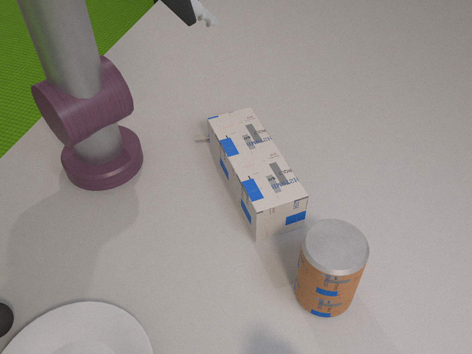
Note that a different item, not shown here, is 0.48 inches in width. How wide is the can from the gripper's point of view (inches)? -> Approximately 2.8 inches.
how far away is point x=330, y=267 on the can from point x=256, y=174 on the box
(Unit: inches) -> 7.4 inches
